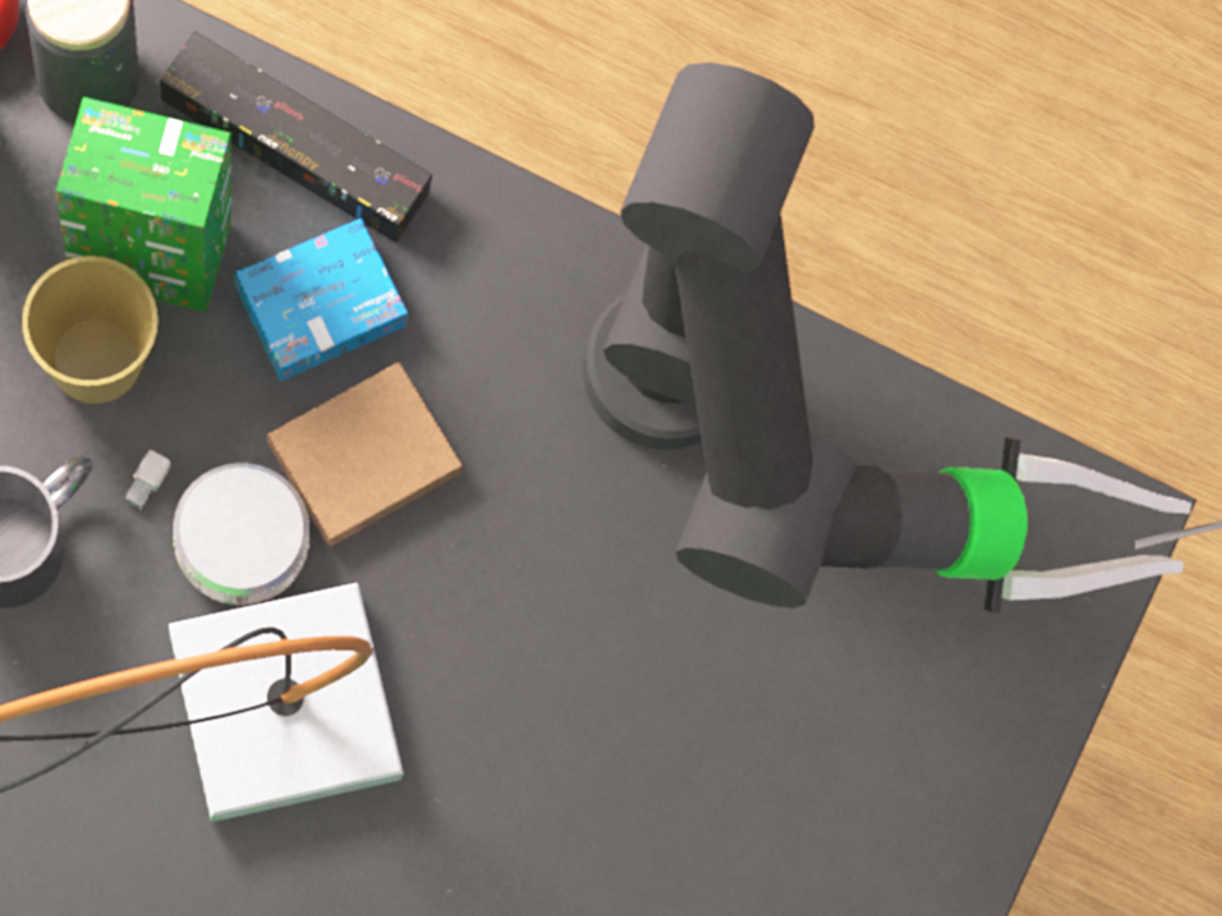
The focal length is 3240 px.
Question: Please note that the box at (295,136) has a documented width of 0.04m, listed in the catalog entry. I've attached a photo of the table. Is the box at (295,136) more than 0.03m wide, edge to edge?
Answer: yes

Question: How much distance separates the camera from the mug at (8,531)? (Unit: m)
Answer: 1.7m

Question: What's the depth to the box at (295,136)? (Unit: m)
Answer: 1.73m

